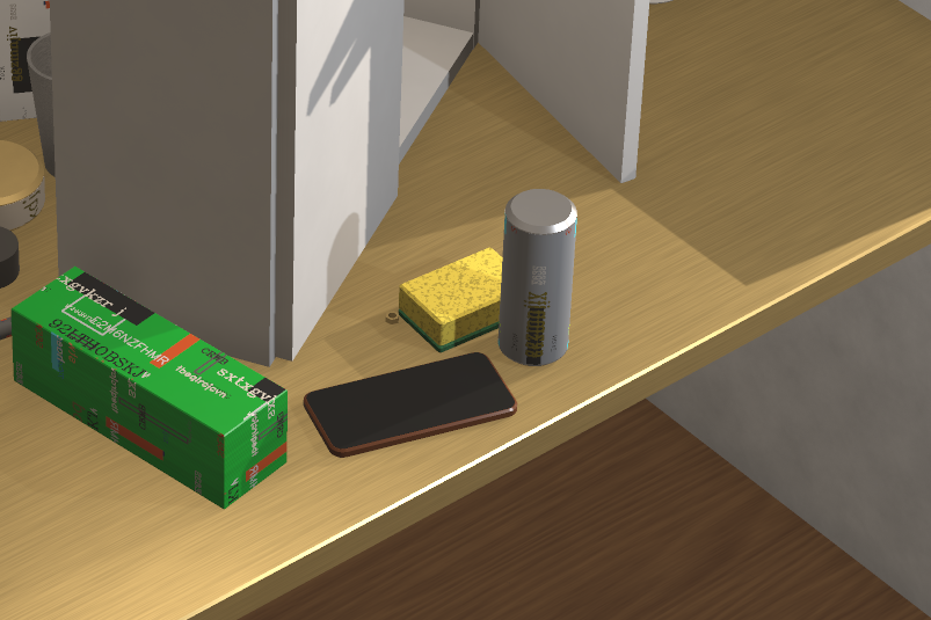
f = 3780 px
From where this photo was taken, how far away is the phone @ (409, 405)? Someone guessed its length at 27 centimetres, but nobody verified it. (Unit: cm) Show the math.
True size ≈ 14.8 cm
Edges: (316, 427), (503, 381)
Size in pixels = √((503 − 316)² + (427 − 381)²) = 193 px
Depth = focal length × true size ÷ size in pixels = 3780 × 14.8 ÷ 193 = 289.9 cm
